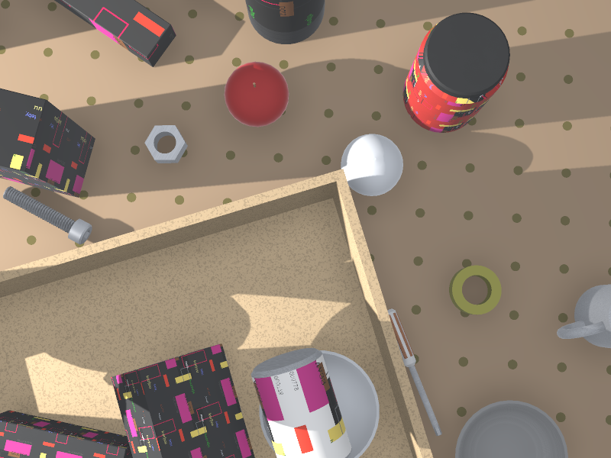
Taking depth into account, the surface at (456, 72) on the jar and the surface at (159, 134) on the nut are 33.4 centimetres apart.
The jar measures 8.2 centimetres across.
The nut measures 3.8 centimetres across.
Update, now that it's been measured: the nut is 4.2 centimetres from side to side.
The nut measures 4.2 centimetres across.
